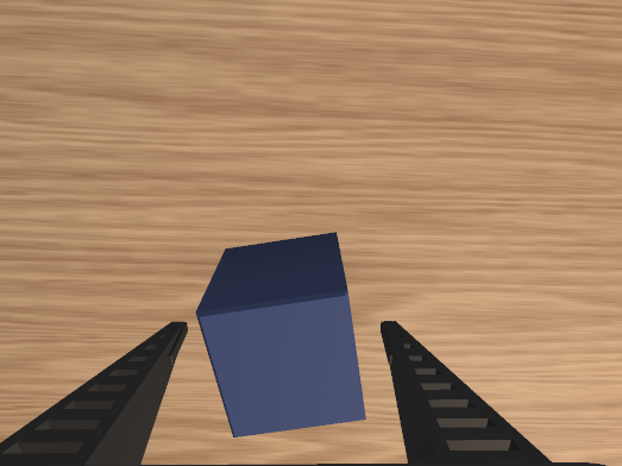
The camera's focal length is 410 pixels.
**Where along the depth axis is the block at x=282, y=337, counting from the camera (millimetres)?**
138

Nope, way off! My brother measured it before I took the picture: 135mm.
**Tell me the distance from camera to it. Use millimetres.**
135

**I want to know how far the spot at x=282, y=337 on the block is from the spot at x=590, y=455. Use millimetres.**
217

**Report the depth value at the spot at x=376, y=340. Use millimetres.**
202

